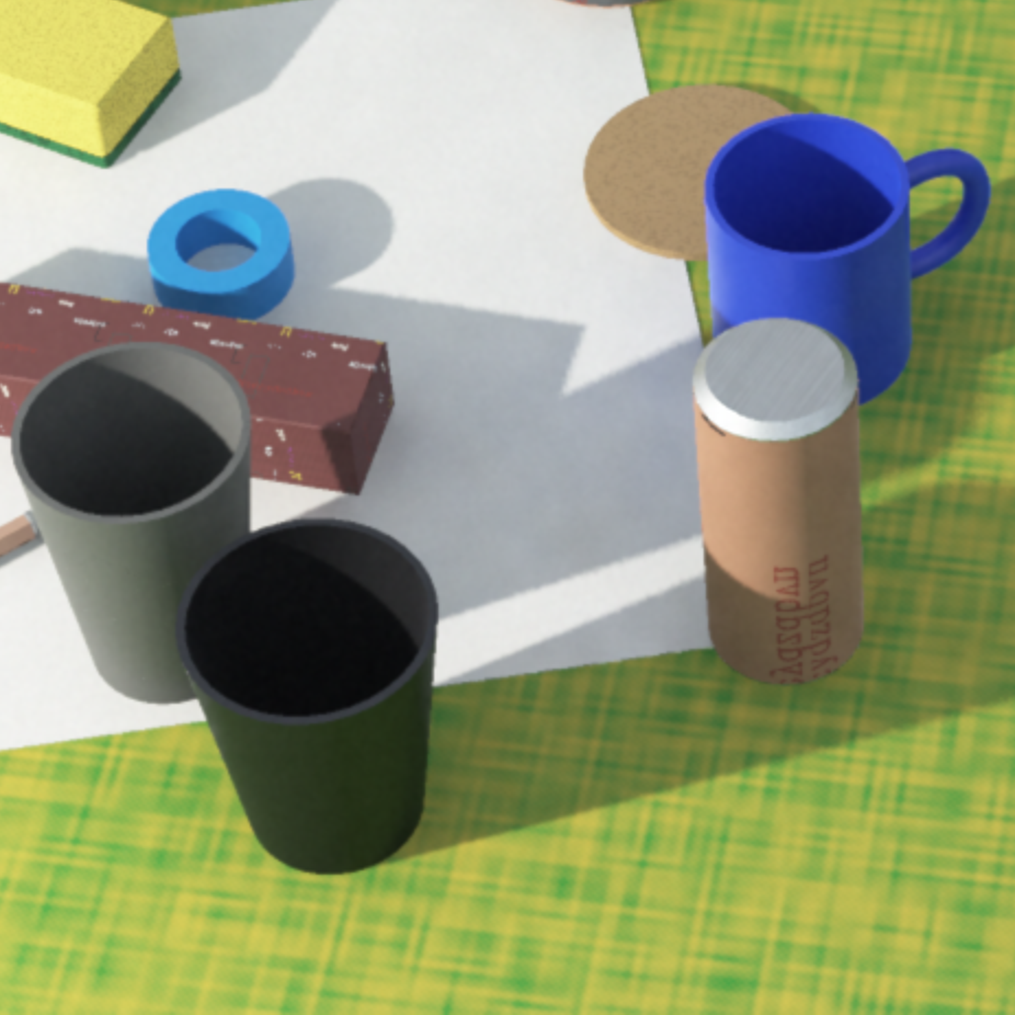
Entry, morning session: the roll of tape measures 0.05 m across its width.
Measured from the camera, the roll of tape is 1.63 m away.
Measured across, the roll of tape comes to 0.05 m.
